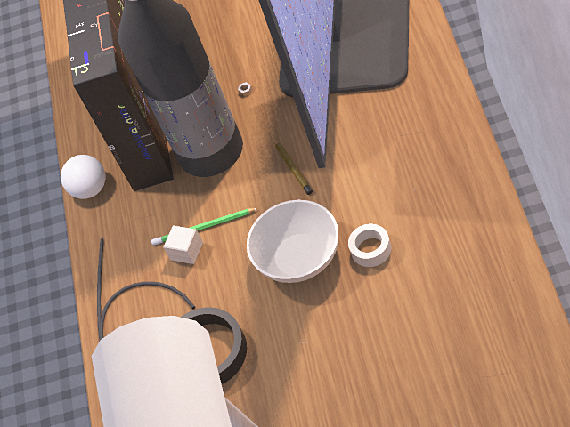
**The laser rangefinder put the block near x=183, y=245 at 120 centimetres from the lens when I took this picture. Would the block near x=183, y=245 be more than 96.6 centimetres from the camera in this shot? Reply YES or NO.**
YES

